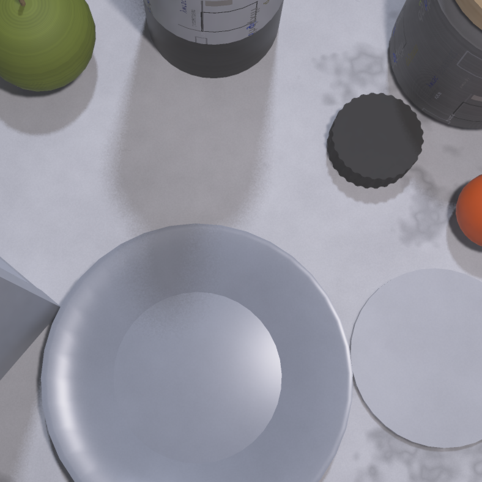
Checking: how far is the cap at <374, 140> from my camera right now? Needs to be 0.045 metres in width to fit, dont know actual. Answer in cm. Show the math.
True size: about 4.7 cm
Edges: (334, 120), (415, 161)
Size in pixels = sqrt((415 - 334)^2 + (161 - 120)^2) = 91 px
Focal length: about 700 px
Distance = focal length * true size / size in pixels = 700 * 4.7 / 91 = 36.2 cm
